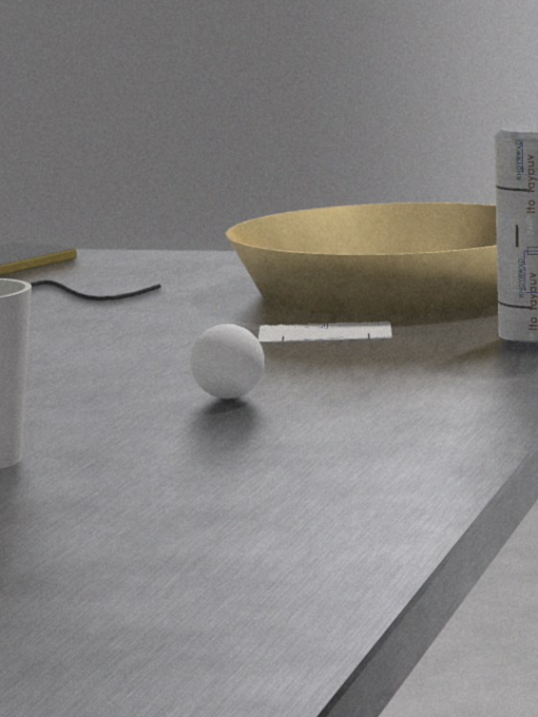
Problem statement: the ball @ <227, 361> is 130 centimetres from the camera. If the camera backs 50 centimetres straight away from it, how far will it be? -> 180 centimetres
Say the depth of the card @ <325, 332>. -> About 149 centimetres
